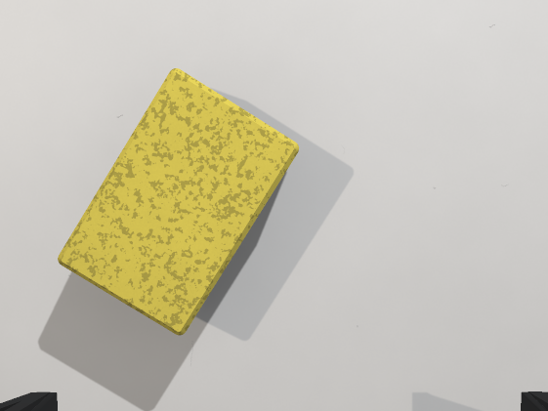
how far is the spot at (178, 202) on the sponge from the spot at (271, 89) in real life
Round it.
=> 7 cm
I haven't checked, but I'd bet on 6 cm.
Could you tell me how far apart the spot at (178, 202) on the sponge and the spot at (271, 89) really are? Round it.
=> 7 cm
